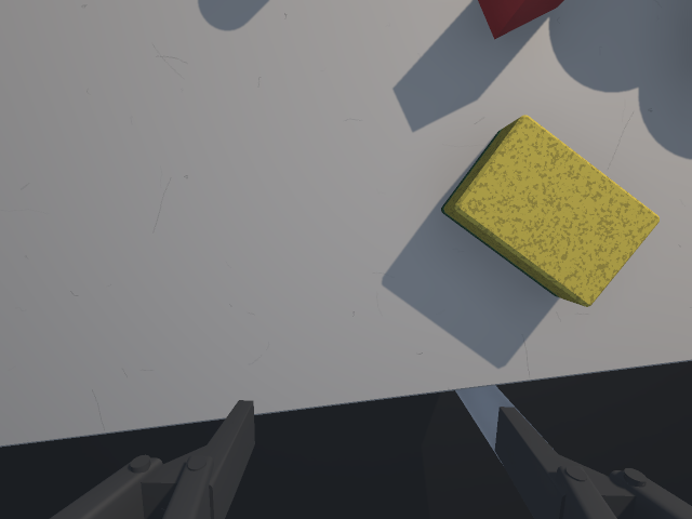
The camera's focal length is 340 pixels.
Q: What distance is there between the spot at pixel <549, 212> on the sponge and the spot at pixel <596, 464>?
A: 148.8 cm
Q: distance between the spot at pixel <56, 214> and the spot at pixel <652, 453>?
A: 176.4 cm
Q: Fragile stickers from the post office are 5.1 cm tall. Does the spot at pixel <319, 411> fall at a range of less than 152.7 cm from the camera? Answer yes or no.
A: yes
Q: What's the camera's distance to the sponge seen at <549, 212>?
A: 19.2 cm
